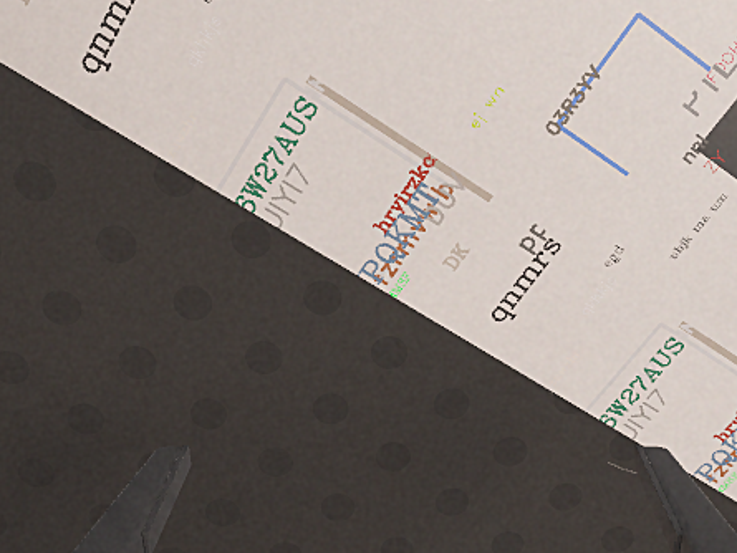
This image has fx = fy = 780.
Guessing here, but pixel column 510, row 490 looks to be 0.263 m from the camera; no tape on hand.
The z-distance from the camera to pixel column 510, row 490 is 0.236 m.
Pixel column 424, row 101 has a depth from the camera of 0.192 m.
